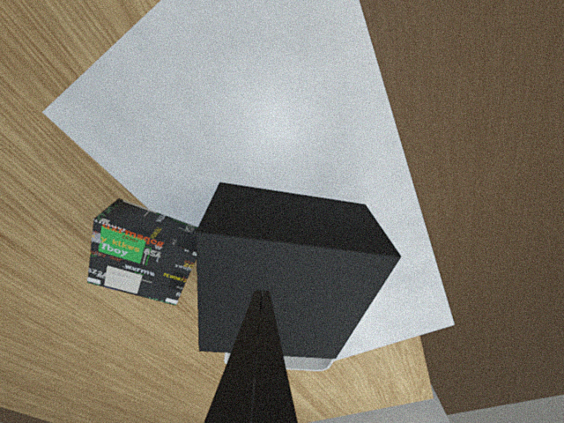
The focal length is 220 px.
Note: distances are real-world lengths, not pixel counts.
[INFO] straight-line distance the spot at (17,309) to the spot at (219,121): 46.4 cm
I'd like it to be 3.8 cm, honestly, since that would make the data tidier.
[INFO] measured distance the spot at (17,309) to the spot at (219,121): 46.4 cm
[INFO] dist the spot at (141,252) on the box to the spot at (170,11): 22.3 cm
